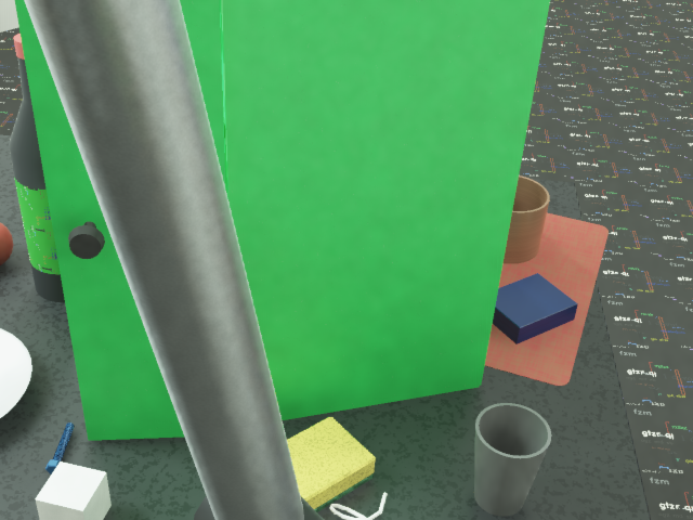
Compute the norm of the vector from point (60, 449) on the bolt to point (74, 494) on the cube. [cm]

9.4cm

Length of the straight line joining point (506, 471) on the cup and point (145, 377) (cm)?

33.1cm

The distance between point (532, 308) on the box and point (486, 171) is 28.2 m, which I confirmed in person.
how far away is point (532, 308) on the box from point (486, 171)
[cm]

I think there's been a mix-up: it looks like 28.2cm, not 28.2 m.

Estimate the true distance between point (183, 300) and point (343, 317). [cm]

41.3cm

